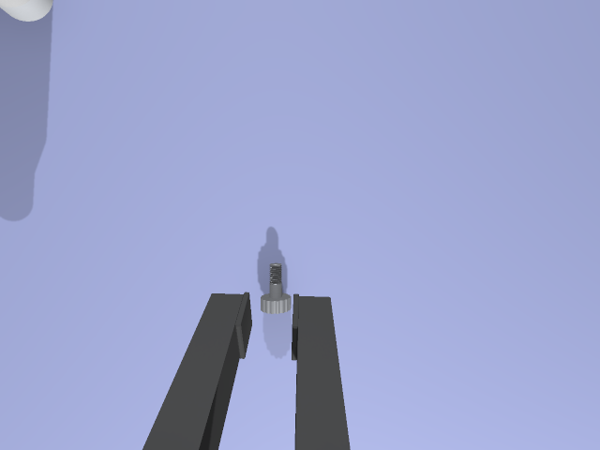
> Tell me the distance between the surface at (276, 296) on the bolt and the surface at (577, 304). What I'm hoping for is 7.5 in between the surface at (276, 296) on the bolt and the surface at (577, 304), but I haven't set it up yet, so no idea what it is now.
13.3 in
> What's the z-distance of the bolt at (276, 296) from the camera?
9 in
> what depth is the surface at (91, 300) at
9.2 in
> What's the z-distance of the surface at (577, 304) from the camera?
10.9 in
